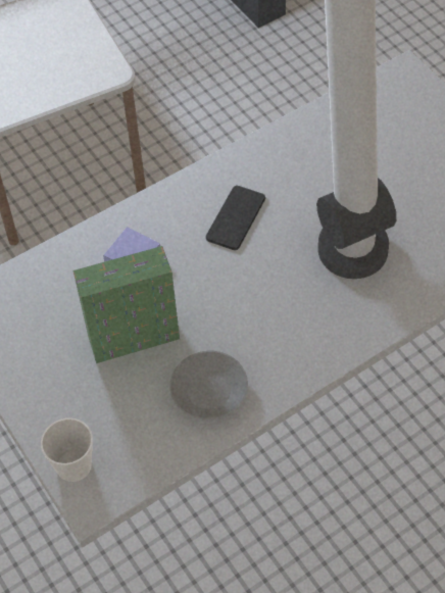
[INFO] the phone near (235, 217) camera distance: 2.5 meters.
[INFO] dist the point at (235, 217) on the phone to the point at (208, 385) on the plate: 0.4 meters.
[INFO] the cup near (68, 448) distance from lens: 2.2 meters.
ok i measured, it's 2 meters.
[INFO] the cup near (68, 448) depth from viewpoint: 2 meters.
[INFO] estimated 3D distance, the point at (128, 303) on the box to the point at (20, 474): 0.9 meters.
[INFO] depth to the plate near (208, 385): 2.1 meters.
